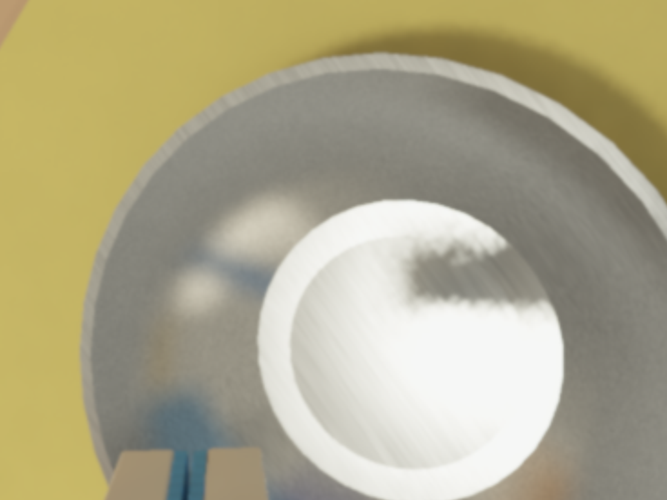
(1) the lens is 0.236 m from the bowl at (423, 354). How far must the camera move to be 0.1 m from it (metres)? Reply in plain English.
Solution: Going by the figure you gave, it's 0.136 m.
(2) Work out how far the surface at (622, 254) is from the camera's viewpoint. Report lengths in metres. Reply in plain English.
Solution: The depth at the surface at (622, 254) is 0.203 m.
